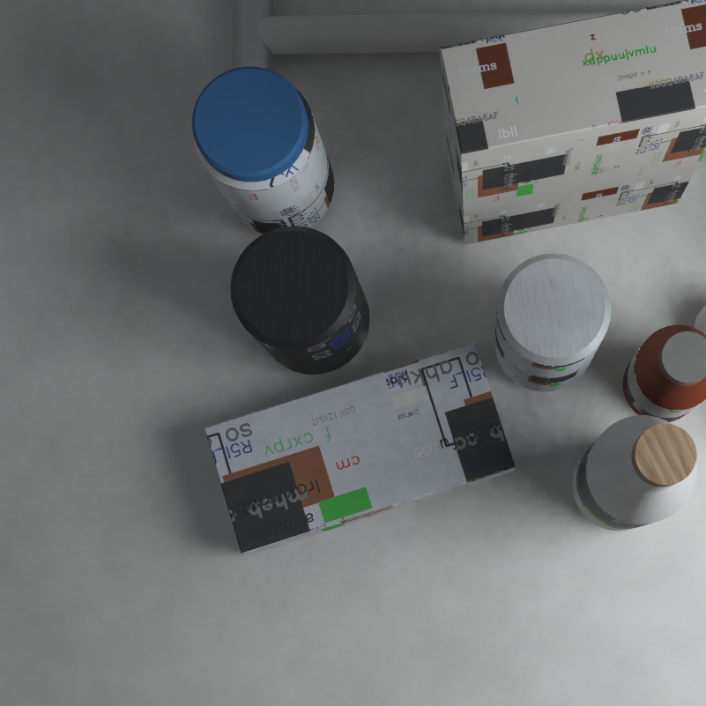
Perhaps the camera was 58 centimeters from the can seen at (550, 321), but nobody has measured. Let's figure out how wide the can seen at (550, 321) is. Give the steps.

Depth ~ 79.0 cm
Opposite edges: (498, 296), (598, 347)
Span in pixels = sqrt((598 - 498)**2 + (347 - 296)**2) = 112 px
Focal length ~ 1370 px
True span = depth * span in pixels / focal length = 79.0 * 112 / 1370 = 6.5 cm
